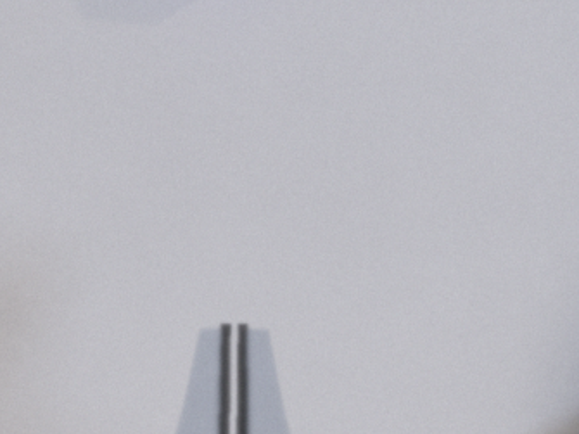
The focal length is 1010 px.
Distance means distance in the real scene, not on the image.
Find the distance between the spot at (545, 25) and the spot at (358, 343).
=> ~3.4 in
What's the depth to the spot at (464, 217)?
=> ~9.2 in
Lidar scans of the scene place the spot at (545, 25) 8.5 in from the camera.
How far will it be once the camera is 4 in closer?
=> 4.5 in
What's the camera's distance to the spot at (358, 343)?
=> ~9.7 in
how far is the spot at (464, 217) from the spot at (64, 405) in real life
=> ~4.3 in
